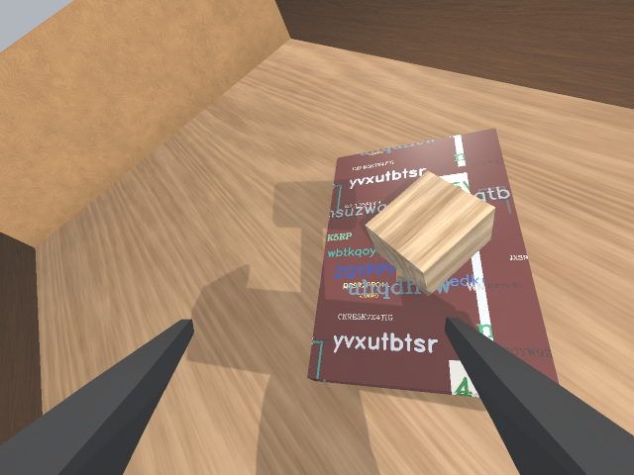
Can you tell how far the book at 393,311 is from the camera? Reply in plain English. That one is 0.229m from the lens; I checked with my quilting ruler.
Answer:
0.229m.
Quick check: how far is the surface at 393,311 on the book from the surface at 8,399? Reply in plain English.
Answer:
I get 1.859m.
